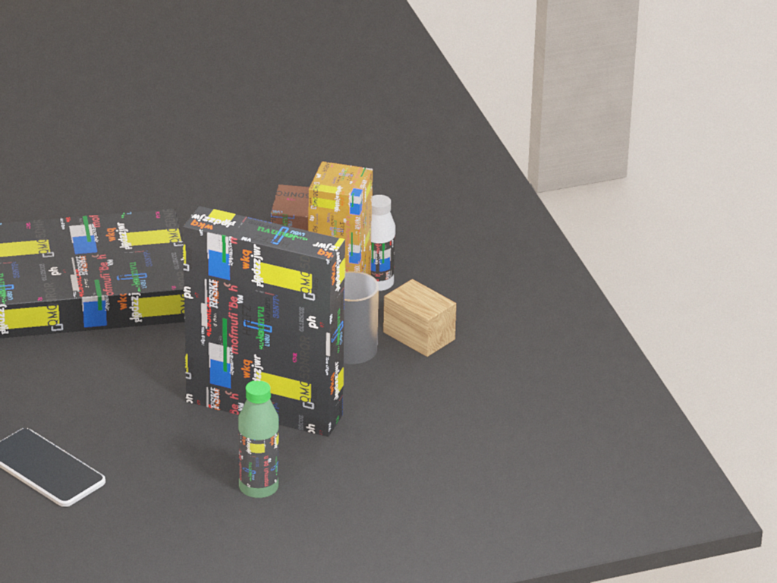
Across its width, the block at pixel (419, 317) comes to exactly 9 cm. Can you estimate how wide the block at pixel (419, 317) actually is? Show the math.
Actual span = 9.0 cm (as stated)
So the width is 9.0 cm.
